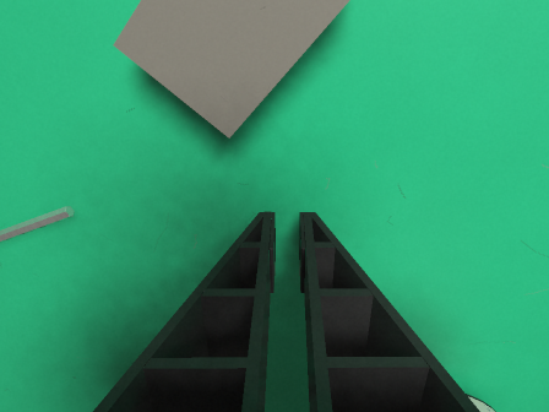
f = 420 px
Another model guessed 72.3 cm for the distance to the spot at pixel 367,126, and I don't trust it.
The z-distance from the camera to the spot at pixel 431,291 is 13.3 cm.
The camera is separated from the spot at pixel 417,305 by 13.7 cm.
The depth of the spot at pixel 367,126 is 10.6 cm.
